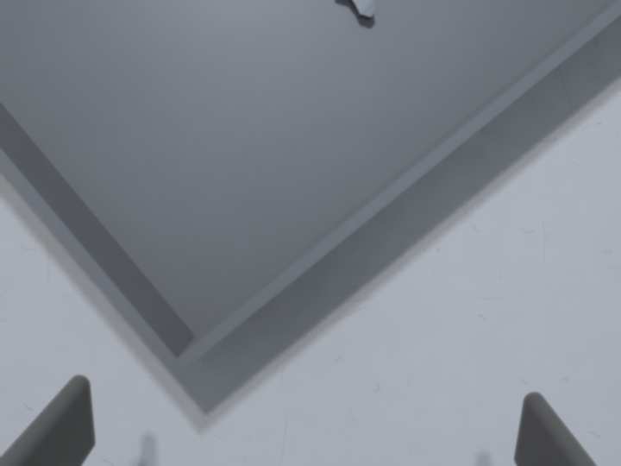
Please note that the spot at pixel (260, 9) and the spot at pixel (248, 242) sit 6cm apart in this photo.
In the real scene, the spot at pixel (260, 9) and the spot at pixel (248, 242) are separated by 6cm, point to point.
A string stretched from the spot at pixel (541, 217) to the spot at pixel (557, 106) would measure 3cm.
